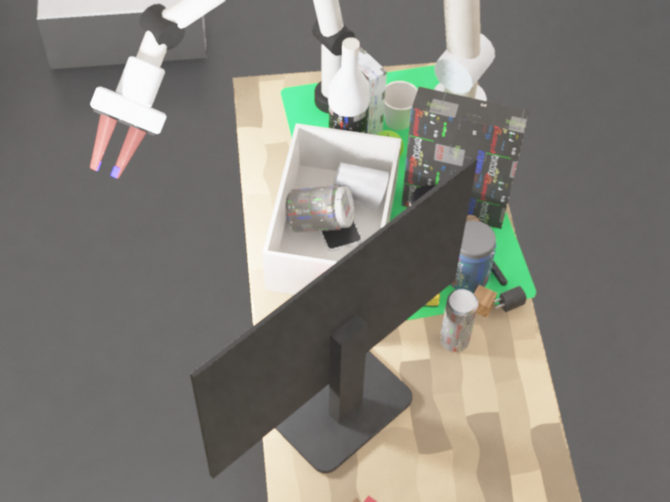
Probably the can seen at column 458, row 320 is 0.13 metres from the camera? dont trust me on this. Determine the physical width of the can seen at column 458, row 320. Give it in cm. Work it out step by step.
Depth ≈ 192.4 cm
Edges: (444, 317), (473, 323)
Size in the image = √((473 − 444)² + (323 − 317)²) = 30 px
Focal length ≈ 1130 px
True size = depth × size in the image / focal length = 192.4 × 30 / 1130 = 5.1 cm
